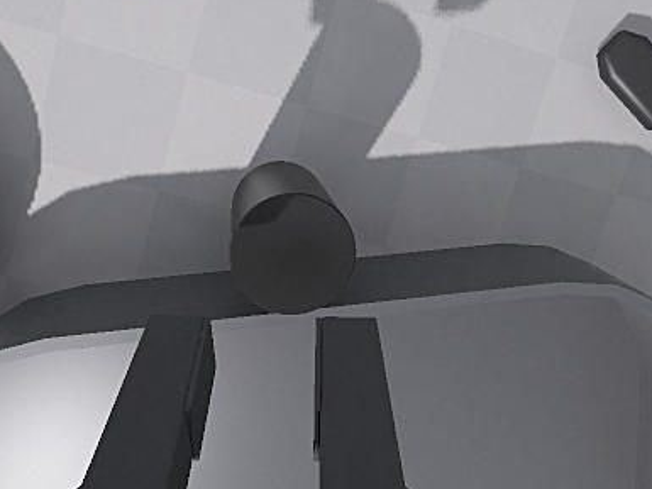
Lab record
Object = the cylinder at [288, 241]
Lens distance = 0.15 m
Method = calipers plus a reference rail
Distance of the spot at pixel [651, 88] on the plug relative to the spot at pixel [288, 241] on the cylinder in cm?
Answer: 13.1
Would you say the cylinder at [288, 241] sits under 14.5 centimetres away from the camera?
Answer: No
